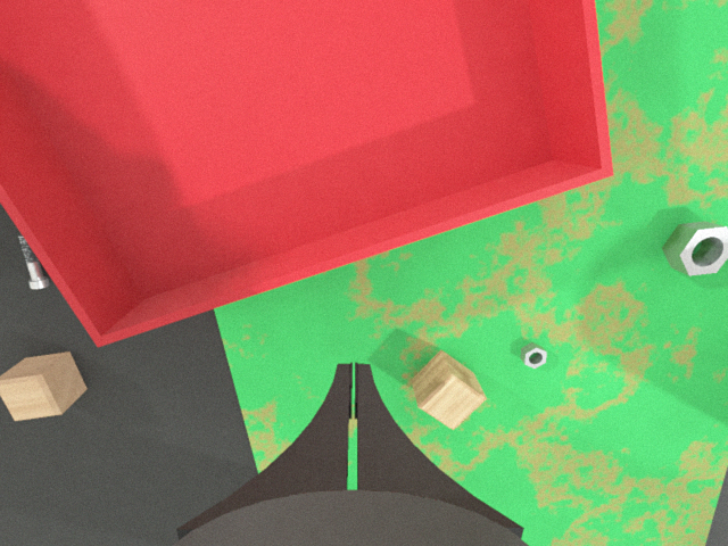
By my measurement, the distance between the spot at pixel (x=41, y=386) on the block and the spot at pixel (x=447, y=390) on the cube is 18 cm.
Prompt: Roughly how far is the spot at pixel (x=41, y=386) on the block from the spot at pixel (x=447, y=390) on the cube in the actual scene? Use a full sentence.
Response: Going straight from the spot at pixel (x=41, y=386) on the block to the spot at pixel (x=447, y=390) on the cube covers 18 cm.

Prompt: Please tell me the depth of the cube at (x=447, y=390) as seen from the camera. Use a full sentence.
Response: The cube at (x=447, y=390) has a depth from the camera of 18.1 cm.

